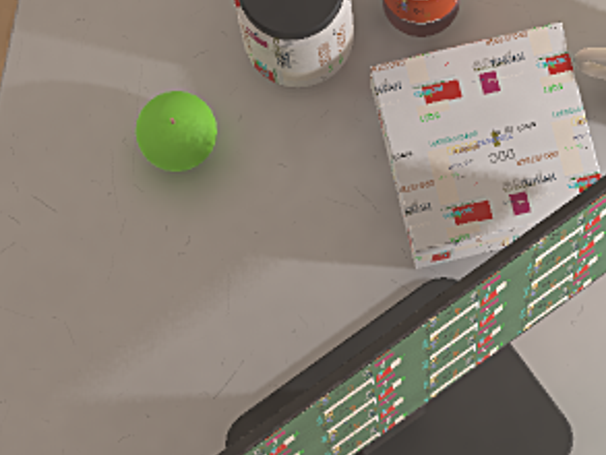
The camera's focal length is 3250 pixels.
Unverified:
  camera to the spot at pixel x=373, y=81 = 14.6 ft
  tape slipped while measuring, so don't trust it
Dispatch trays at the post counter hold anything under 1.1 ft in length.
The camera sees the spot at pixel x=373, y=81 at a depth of 7.9 ft.
